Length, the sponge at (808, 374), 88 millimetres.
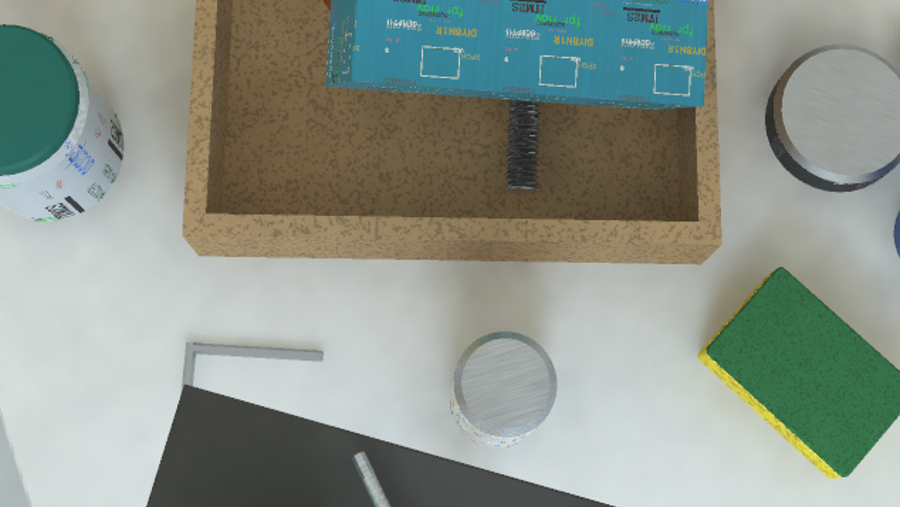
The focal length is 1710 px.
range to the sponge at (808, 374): 823 millimetres
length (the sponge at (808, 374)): 88 millimetres
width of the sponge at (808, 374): 60 millimetres
